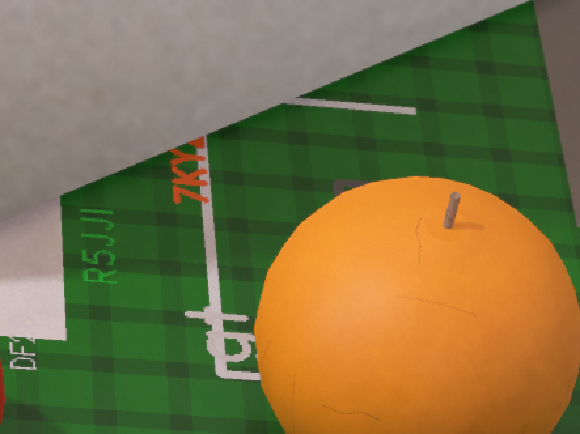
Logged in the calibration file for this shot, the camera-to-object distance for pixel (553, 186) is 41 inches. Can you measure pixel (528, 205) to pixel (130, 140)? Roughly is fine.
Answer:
4 inches
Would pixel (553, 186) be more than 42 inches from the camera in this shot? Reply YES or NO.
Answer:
NO
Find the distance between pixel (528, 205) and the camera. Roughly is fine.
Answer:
41 inches
